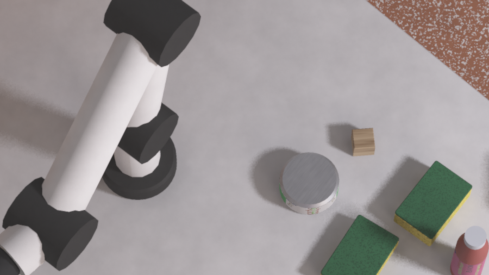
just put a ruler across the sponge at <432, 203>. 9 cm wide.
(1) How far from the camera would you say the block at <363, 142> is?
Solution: Around 426 cm
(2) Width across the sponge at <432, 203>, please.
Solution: 9 cm
